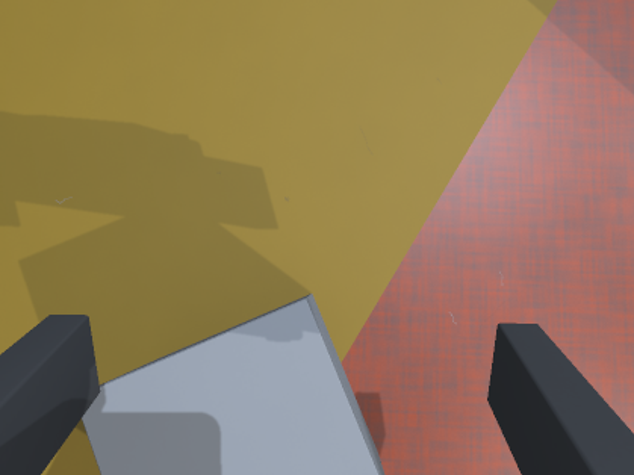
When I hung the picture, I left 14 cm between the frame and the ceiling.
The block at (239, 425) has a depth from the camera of 12.1 cm.
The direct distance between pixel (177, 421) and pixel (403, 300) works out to 9.4 cm.
